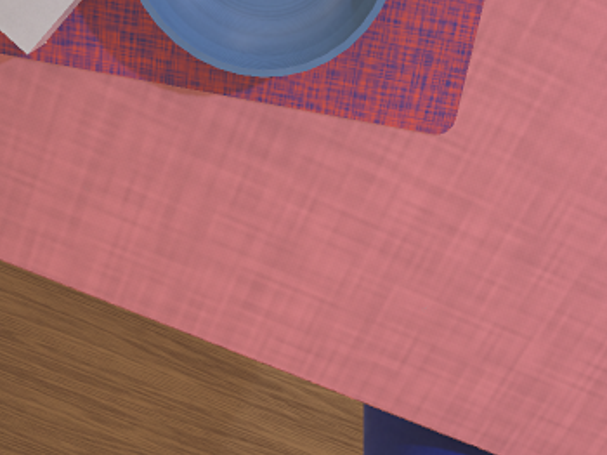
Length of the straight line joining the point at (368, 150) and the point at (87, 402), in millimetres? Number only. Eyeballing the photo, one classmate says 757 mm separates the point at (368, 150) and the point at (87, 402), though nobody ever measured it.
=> 1115
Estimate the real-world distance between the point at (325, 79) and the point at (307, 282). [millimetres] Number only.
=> 100
